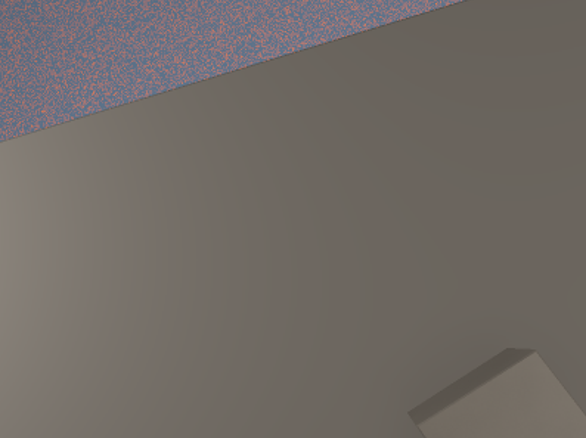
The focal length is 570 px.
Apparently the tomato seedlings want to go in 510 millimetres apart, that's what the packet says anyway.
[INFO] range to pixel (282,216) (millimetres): 370
